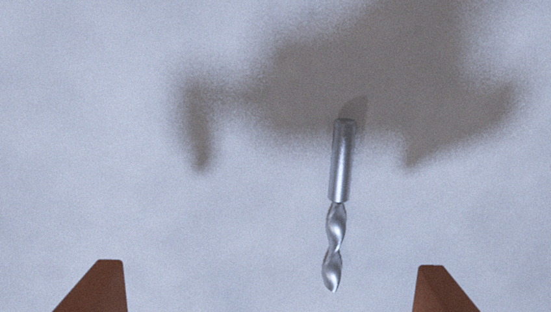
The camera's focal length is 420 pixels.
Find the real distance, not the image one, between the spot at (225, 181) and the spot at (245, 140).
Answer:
About 26 millimeters
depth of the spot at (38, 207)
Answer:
About 225 millimeters
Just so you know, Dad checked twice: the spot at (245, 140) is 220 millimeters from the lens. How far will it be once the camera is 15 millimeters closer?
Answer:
205 millimeters
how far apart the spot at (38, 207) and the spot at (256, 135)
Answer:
About 124 millimeters
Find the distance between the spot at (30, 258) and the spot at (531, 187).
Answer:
About 283 millimeters
